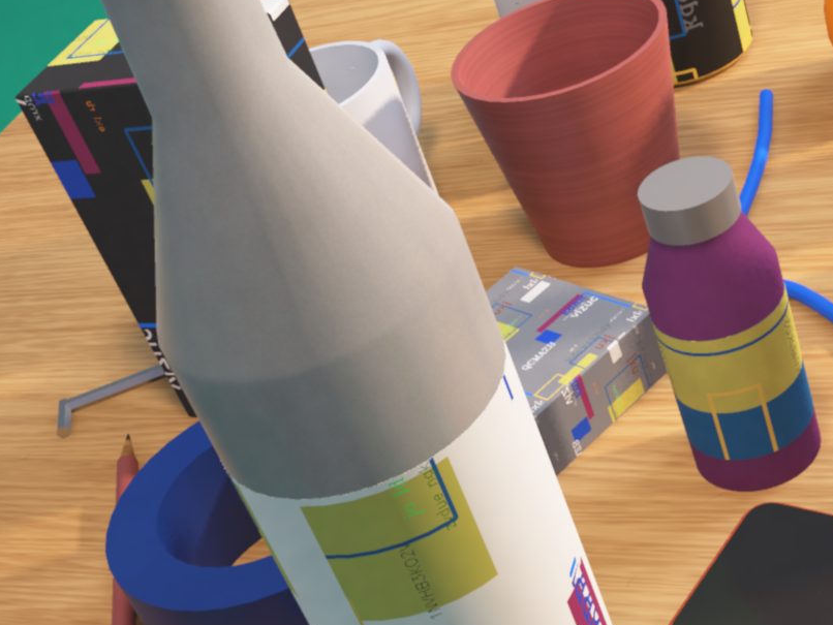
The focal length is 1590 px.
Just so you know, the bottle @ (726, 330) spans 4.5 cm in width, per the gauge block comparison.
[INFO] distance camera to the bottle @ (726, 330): 51.9 cm
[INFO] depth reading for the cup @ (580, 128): 64.8 cm
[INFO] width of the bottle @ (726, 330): 4.5 cm
